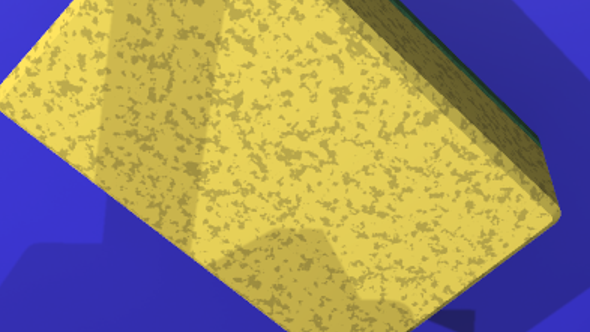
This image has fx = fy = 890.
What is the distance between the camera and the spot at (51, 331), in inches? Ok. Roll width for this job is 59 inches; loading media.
~10.1 inches
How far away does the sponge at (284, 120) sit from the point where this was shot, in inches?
~7 inches
